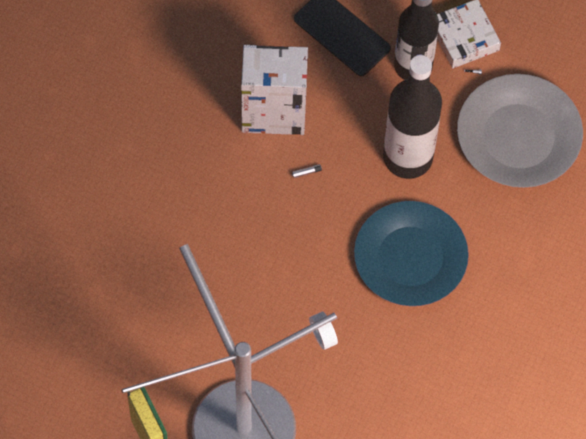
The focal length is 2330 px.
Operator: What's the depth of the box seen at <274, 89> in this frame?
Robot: 339cm
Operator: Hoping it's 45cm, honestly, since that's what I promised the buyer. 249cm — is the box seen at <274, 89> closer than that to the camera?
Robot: no
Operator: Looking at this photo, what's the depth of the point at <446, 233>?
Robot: 346cm
